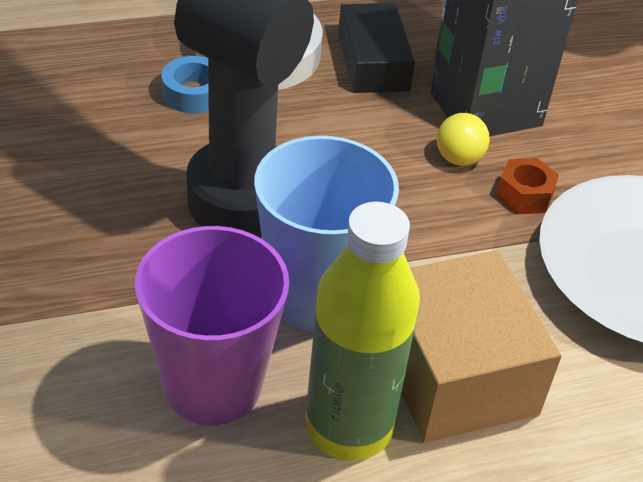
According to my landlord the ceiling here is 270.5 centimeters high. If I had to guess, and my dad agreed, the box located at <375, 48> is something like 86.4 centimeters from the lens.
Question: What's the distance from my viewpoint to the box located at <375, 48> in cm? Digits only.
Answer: 86.7

